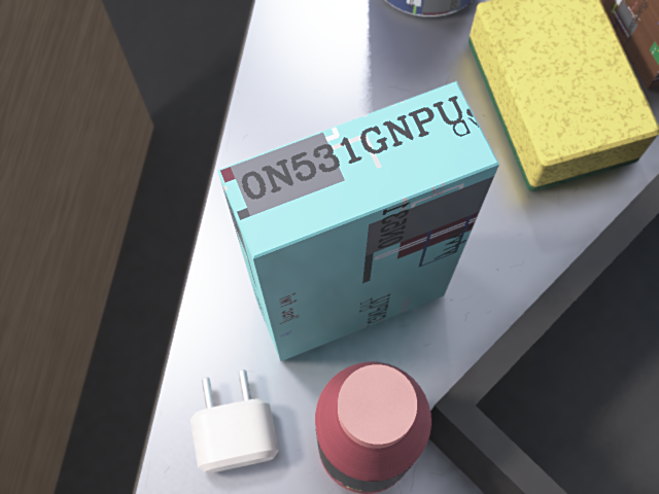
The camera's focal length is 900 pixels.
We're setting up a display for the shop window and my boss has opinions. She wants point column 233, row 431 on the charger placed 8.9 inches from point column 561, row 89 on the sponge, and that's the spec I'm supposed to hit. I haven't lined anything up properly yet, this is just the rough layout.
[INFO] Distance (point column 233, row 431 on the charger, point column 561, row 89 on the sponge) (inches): 9.8
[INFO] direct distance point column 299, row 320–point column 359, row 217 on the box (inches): 4.2
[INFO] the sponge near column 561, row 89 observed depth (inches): 19
